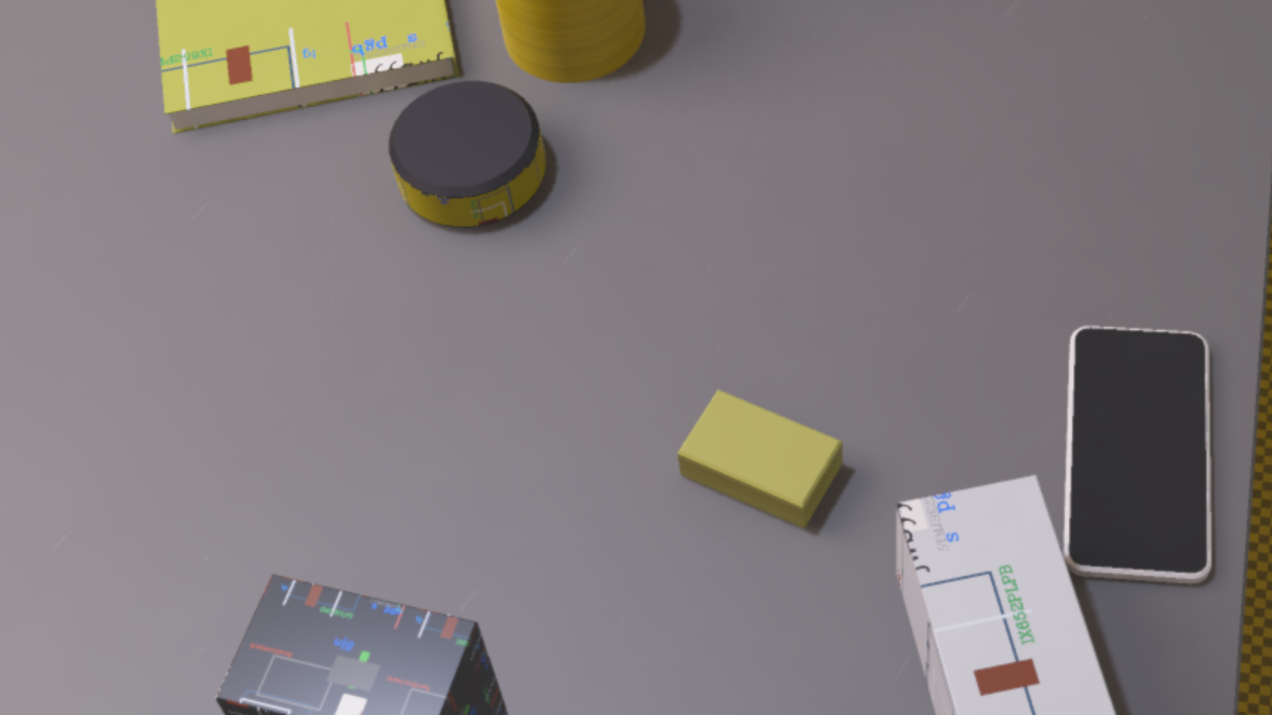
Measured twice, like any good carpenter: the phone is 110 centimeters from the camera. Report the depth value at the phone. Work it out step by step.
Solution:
Distance = 110.0 cm (from the question)
There's nothing to calculate: the depth is 110.0 cm.
